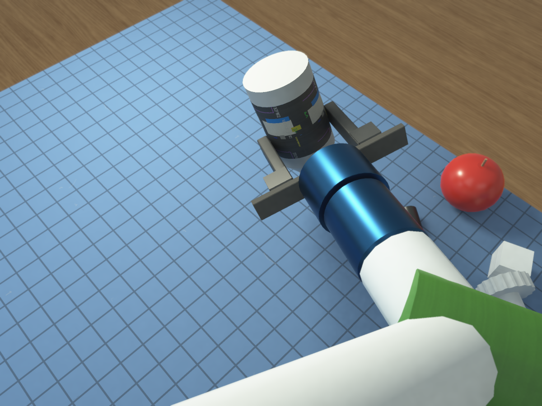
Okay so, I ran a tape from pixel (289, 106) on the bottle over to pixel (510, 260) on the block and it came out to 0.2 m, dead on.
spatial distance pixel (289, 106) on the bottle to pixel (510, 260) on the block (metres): 0.2
